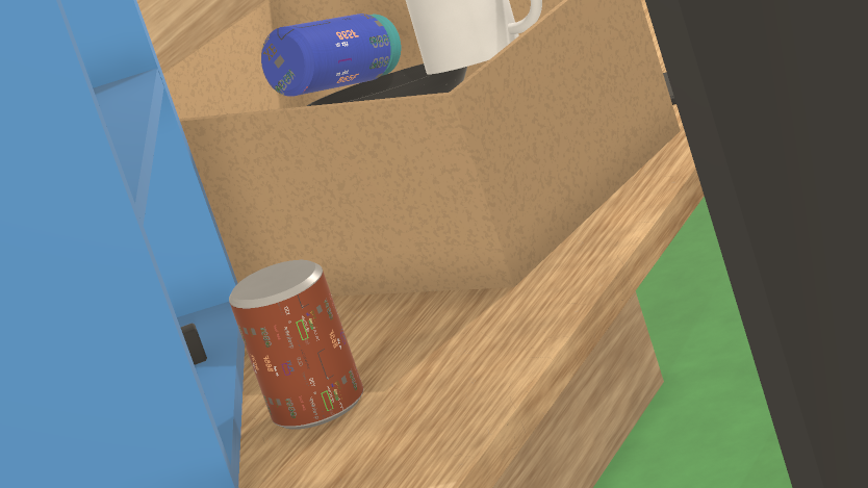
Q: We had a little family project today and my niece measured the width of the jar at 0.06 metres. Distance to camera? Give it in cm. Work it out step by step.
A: Physical size = 6.0 cm (given)
Opposite edges: (324, 19), (337, 87)
Size in pixels = sqrt((337 - 324)^2 + (87 - 19)^2) = 69 px
Focal length: about 2900 px
Depth = focal length * physical size / size in pixels = 2900 * 6.0 / 69 = 252.2 cm
